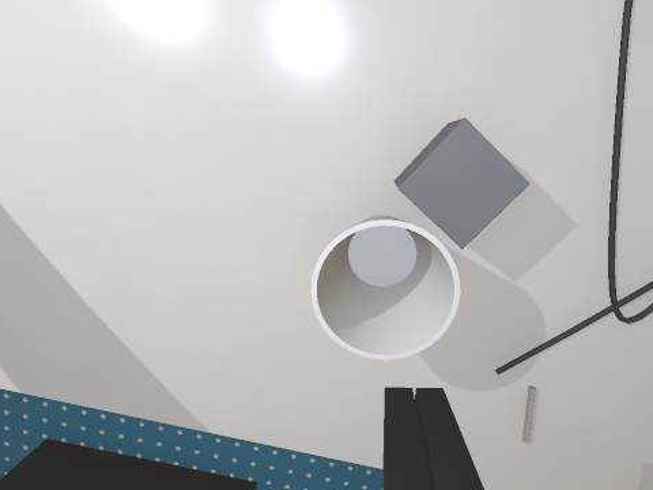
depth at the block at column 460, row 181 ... 0.206 metres
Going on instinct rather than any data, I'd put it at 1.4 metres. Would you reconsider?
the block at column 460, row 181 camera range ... 0.206 metres
